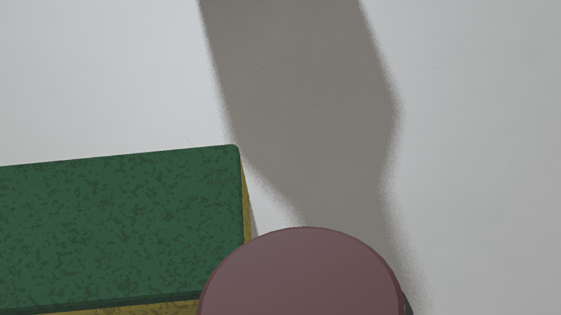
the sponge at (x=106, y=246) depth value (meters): 0.97
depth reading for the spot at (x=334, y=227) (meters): 1.01
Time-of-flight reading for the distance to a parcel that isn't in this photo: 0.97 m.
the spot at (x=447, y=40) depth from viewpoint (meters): 1.05
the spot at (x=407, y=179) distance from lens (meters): 1.02
